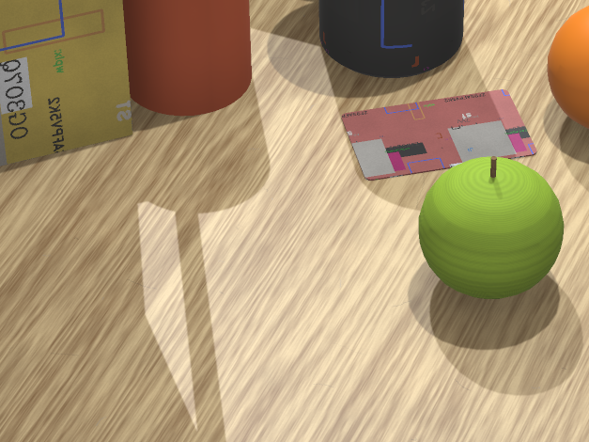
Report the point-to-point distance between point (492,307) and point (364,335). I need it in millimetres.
61 millimetres

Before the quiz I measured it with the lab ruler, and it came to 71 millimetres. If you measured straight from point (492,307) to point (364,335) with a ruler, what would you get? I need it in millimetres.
71 millimetres

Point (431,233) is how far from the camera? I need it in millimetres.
1237 millimetres

